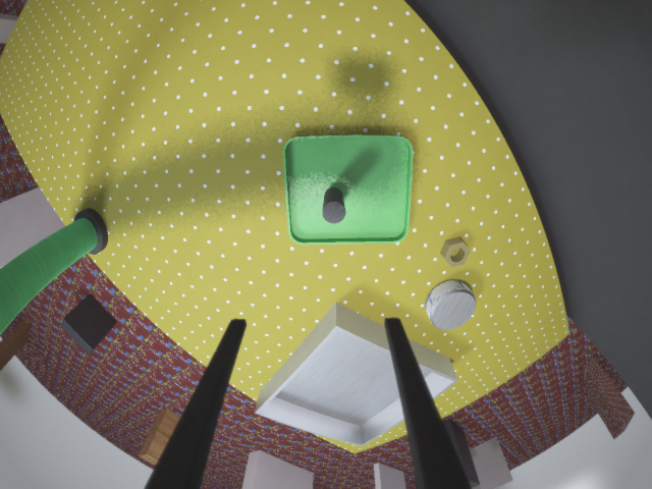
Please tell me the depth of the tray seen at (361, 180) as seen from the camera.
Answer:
About 14.4 inches
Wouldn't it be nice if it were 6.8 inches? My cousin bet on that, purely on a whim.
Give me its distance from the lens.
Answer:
About 14.4 inches
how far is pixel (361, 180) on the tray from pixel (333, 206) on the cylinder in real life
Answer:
About 3.4 inches
